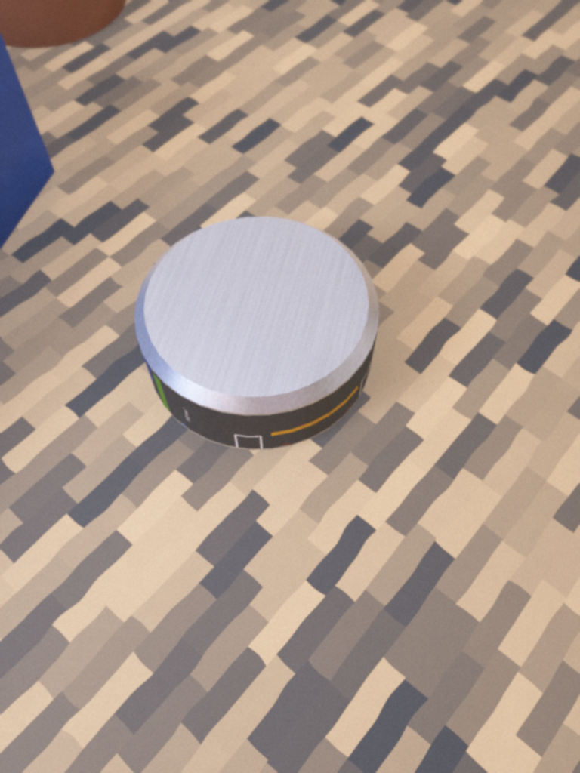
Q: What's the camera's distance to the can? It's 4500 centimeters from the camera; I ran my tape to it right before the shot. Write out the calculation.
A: 4500 centimeters can't be right, so I'll go by the picture.
Actual size ≈ 8.2 cm
Edges: (148, 369), (376, 293)
Size in the image = √((376 - 148)² + (369 - 293)²) = 240 px
Focal length ≈ 670 px
Distance = focal length × actual size / size in the image = 670 × 8.2 / 240 = 22.9 cm
